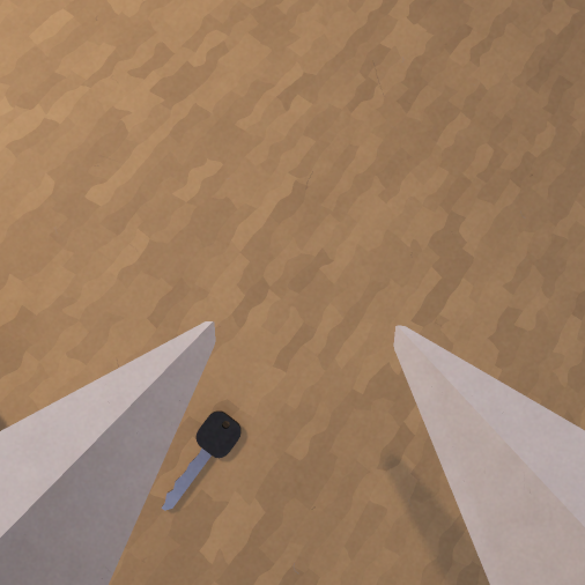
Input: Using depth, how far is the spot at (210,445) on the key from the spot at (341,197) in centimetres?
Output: 15.9 centimeters
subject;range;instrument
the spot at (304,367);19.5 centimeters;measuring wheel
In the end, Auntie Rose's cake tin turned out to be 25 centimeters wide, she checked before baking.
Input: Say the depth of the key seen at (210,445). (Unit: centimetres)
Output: 18.1 centimeters
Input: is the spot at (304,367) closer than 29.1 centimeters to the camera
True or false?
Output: true
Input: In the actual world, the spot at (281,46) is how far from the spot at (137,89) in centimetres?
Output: 9.6 centimeters
